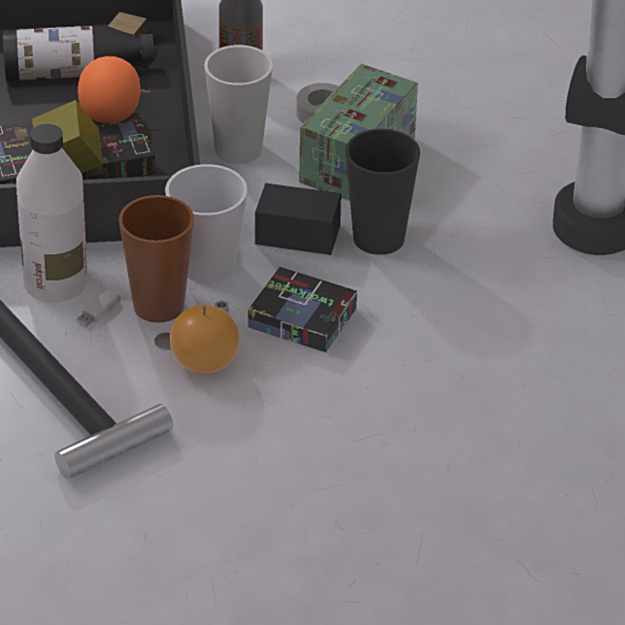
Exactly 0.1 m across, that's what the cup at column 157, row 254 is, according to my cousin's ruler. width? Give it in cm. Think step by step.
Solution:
Real span = 10.0 cm (given)
So the width is 10.0 cm.
